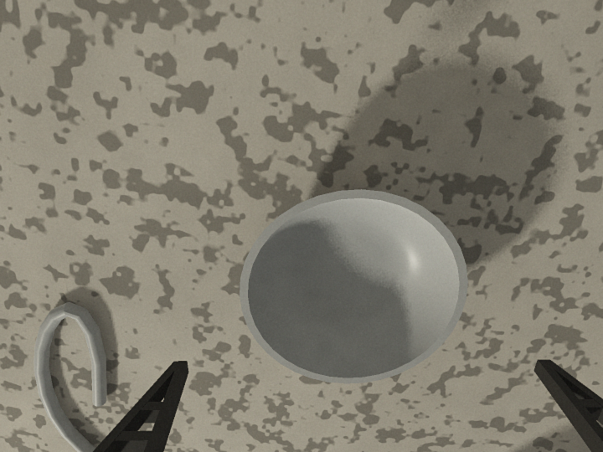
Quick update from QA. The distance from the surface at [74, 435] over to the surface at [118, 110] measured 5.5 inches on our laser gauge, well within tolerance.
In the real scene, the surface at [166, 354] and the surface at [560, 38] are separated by 6.6 inches, point to point.
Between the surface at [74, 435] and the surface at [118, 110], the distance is 5.5 inches.
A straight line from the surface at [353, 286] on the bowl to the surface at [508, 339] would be 2.6 inches long.
